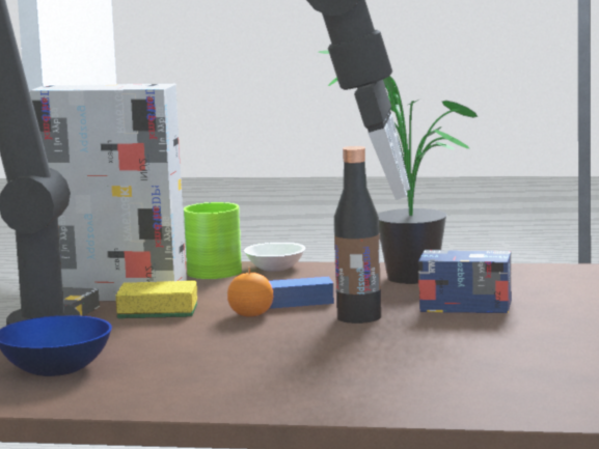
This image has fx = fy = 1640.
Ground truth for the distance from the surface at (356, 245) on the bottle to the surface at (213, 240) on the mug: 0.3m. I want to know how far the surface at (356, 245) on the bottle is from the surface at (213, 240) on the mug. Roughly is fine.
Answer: 0.3m
